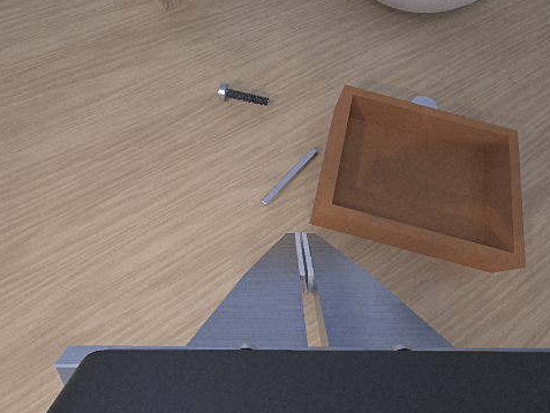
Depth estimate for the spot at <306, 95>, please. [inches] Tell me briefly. Looks like 10.8 in.
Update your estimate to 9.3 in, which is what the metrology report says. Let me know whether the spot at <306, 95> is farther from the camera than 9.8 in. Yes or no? No.
